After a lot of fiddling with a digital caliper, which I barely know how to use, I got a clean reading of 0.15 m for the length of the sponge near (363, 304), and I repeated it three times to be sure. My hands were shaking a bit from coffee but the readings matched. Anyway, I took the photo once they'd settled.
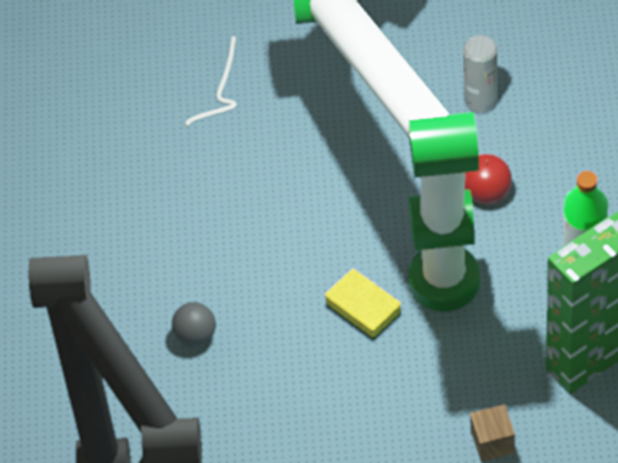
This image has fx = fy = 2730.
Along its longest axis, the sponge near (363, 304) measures 0.15 m.
